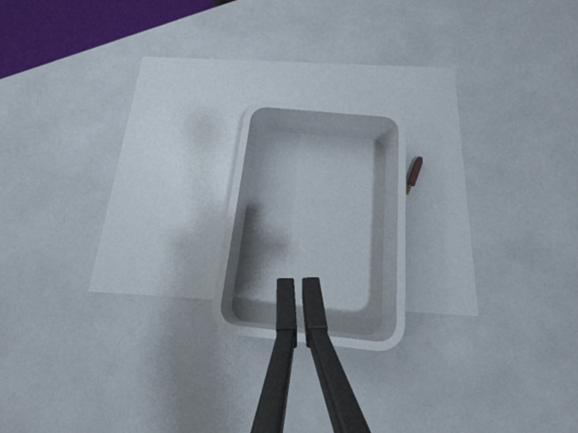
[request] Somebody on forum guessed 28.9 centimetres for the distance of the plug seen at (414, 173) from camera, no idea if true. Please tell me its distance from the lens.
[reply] Approx. 35.6 centimetres
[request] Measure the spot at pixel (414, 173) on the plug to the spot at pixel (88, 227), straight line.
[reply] Approx. 39.9 centimetres
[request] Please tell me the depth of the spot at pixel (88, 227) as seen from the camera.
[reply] Approx. 35.9 centimetres
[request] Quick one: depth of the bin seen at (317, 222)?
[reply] Approx. 35 centimetres
